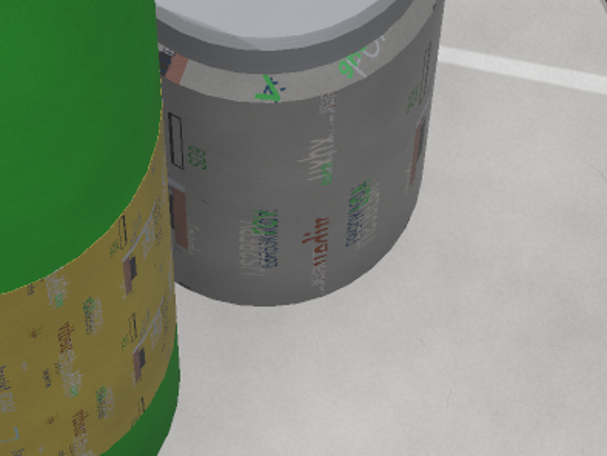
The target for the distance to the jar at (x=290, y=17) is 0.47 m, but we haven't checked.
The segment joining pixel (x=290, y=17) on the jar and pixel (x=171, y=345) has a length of 0.108 m.
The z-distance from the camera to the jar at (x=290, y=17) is 0.592 m.
